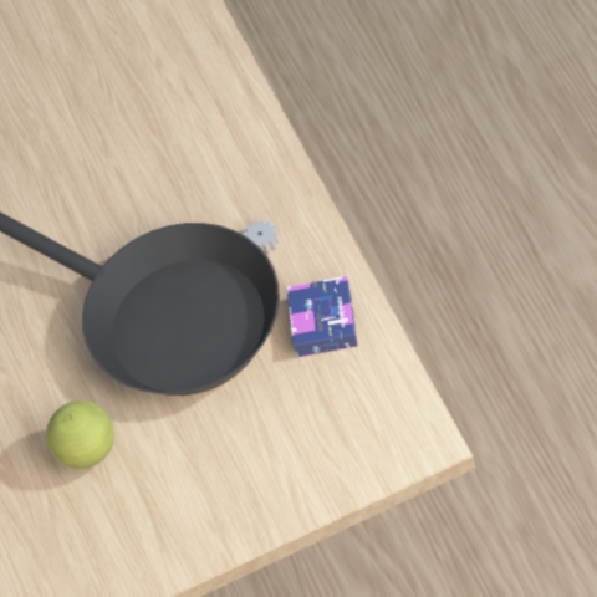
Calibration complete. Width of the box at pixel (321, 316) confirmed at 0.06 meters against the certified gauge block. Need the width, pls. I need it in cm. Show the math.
Physical size = 6.0 cm, as given
Answer: 6.0 cm
